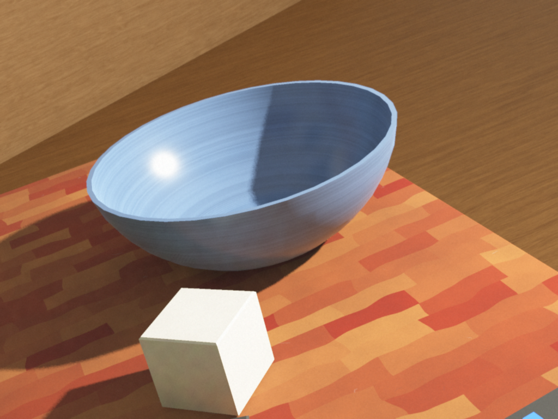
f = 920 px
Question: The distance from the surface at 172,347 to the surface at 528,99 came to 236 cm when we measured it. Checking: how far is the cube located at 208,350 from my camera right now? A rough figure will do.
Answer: 34 cm

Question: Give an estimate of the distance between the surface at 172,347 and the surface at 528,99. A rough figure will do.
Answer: 236 cm

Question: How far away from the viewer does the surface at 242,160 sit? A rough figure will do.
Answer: 53 cm

